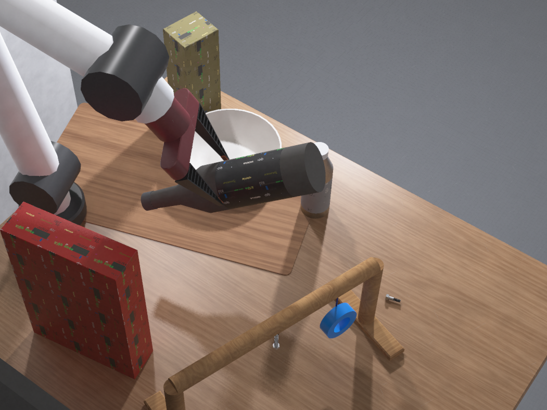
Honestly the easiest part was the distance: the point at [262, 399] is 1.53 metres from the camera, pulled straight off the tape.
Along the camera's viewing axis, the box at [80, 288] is 1.4 metres out.
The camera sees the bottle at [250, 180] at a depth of 1.47 metres.
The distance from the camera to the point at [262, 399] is 1.53 metres.
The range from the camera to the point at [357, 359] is 1.58 metres.
